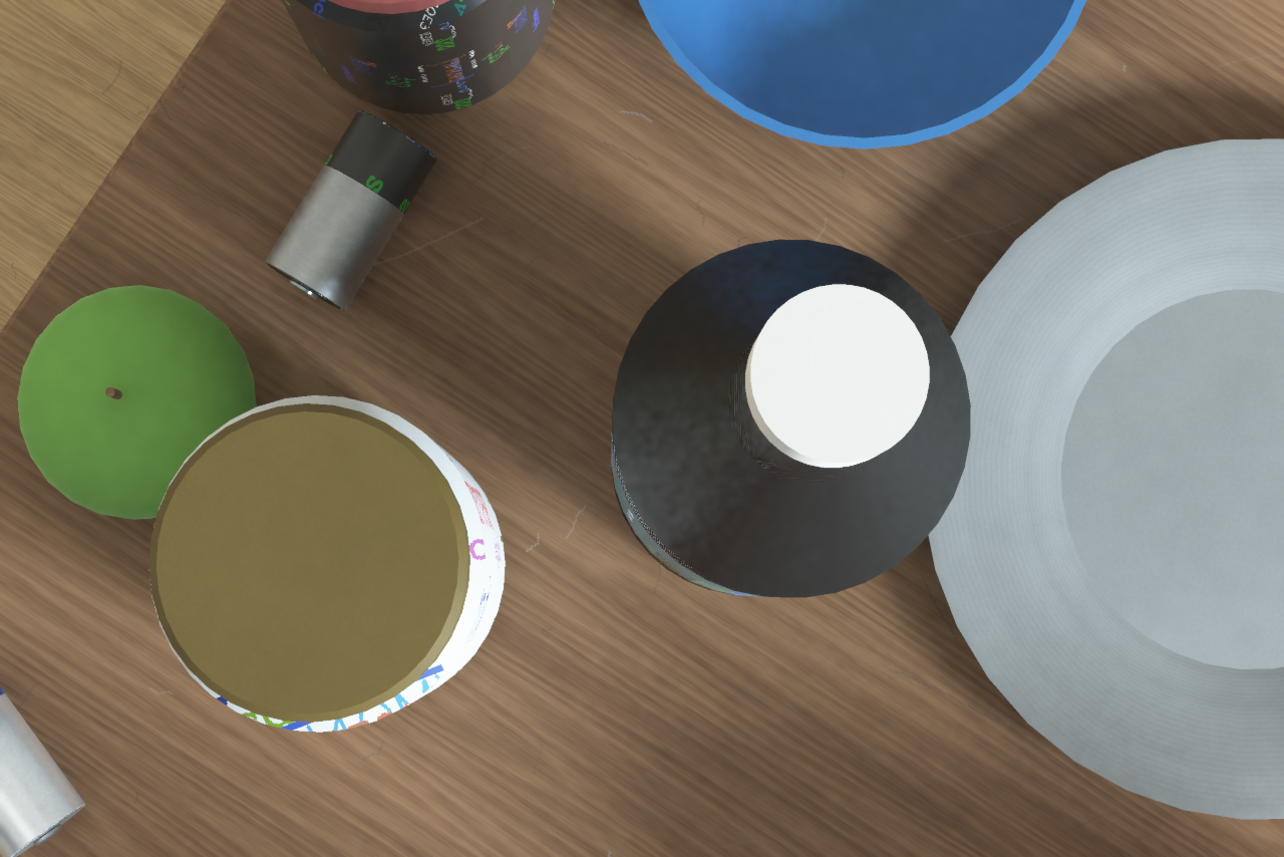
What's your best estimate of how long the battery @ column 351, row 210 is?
~5.1 centimetres
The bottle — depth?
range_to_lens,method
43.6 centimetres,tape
43.6 centimetres
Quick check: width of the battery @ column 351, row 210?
~2.6 centimetres
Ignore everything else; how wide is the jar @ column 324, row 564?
~8 centimetres
